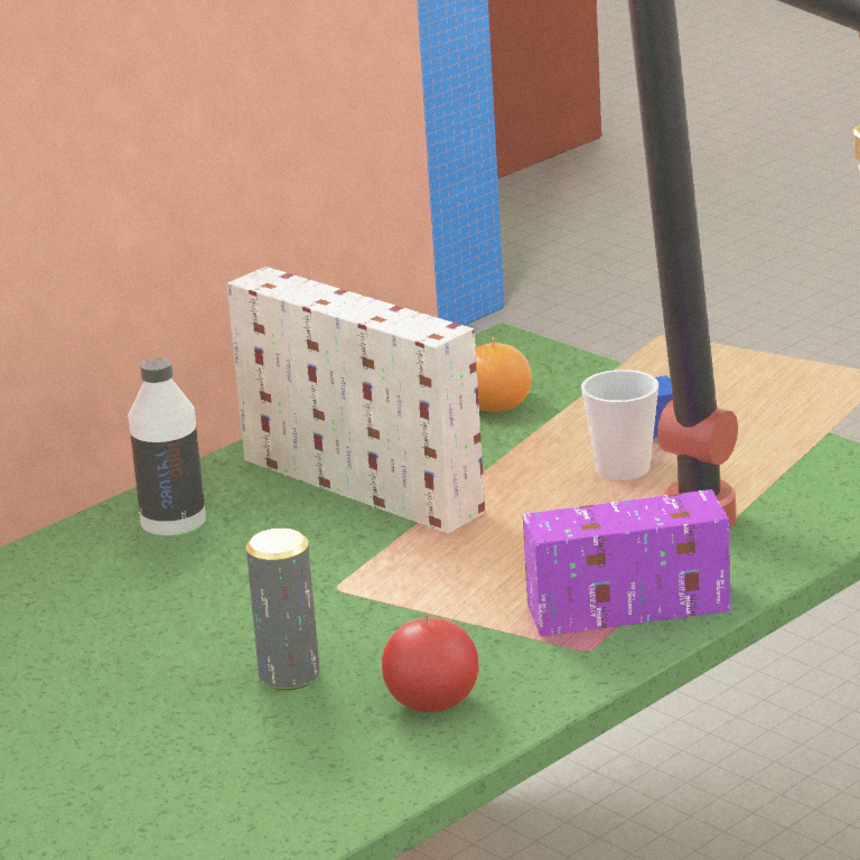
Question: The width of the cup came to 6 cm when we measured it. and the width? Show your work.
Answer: Actual size ≈ 6.0 cm (from the question)
So the width is 6.0 cm.
